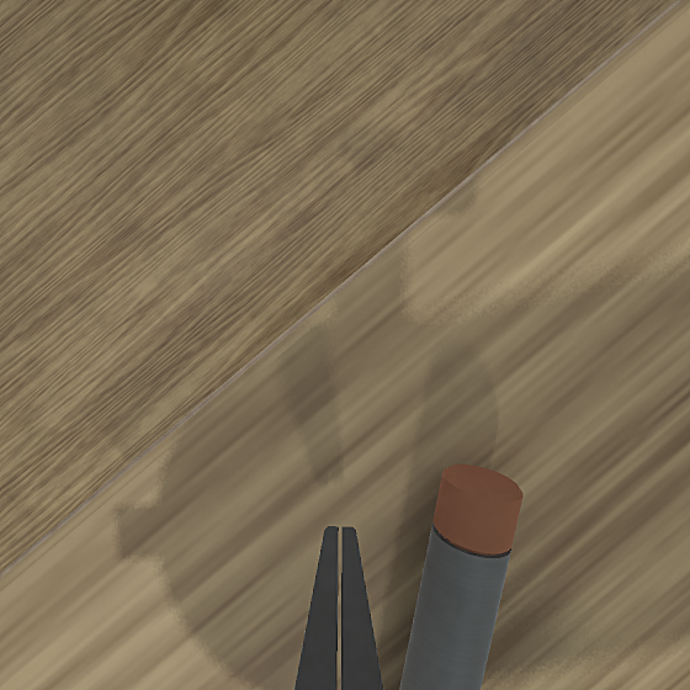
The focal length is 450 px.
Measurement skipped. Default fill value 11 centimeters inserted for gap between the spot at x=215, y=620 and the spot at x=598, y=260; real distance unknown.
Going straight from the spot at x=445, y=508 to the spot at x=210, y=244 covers 95.4 centimeters.
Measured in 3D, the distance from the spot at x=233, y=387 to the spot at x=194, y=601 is 4.8 centimeters.
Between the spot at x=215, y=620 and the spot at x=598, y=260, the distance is 11.5 centimeters.
